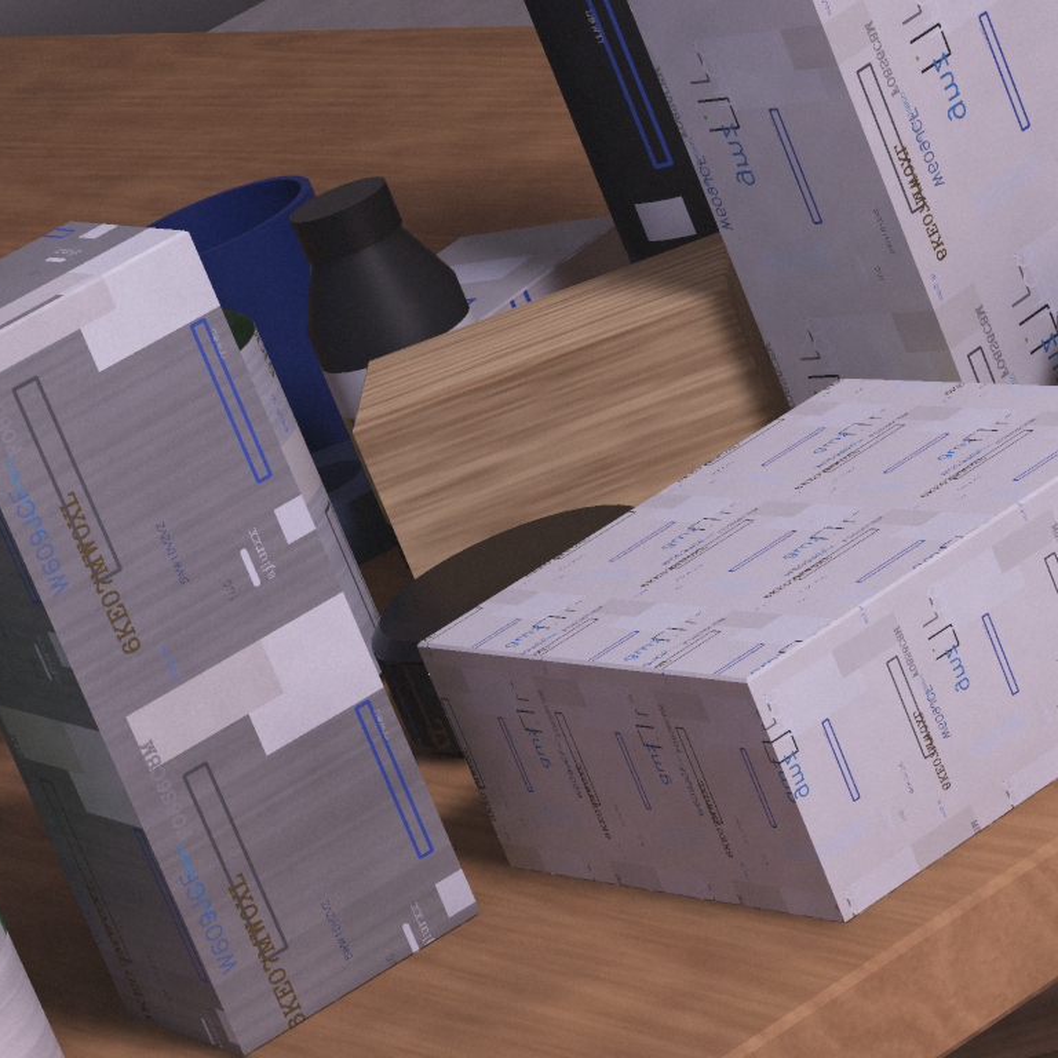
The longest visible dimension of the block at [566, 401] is 0.11 m.
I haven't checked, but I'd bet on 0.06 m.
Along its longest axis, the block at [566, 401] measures 0.11 m.
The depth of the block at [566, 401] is 1.62 m.
